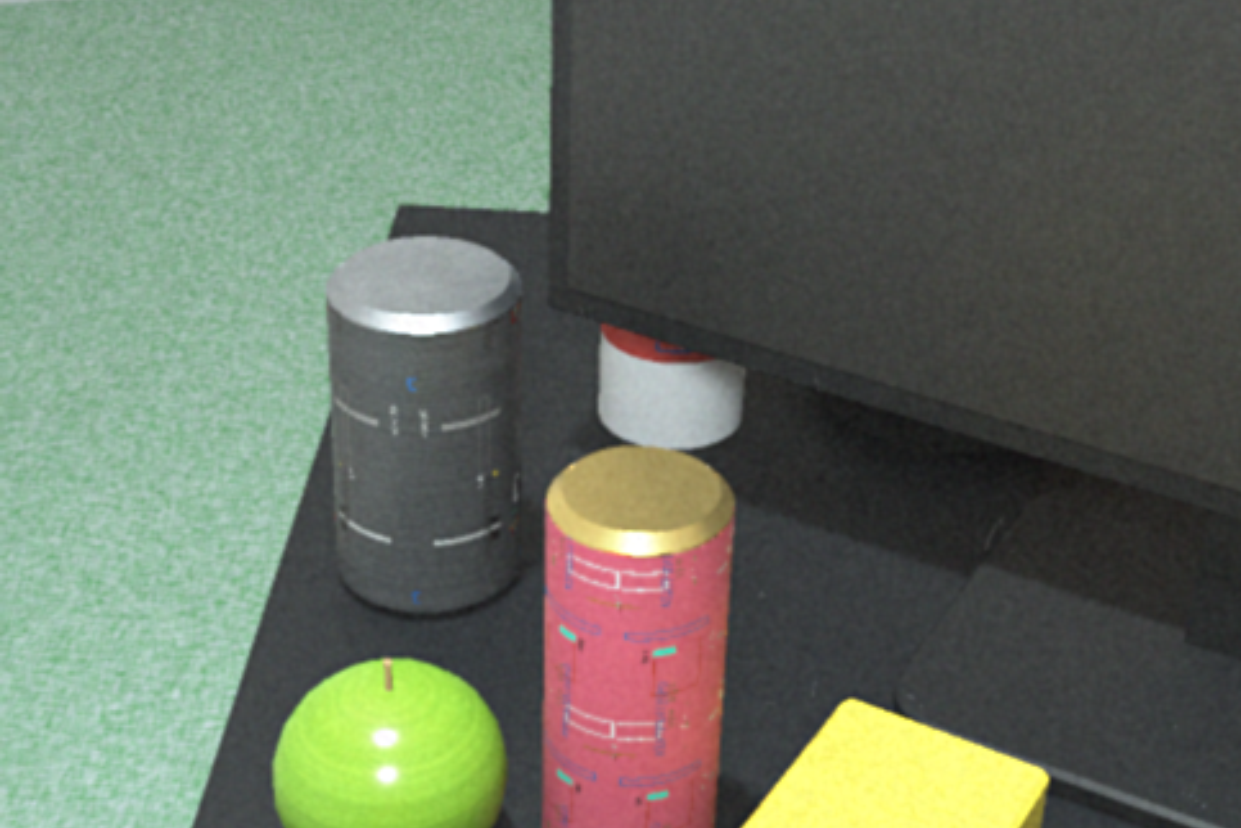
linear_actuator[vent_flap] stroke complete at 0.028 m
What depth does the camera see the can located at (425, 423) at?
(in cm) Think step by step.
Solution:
Actual size ≈ 13.3 cm
Edge pixels: (423, 237), (423, 613)
Size in the image = 613 - 237 = 376 px
Focal length ≈ 2150 px
Depth = focal length * actual size / size in the image = 2150 * 13.3 / 376 = 76.1 cm
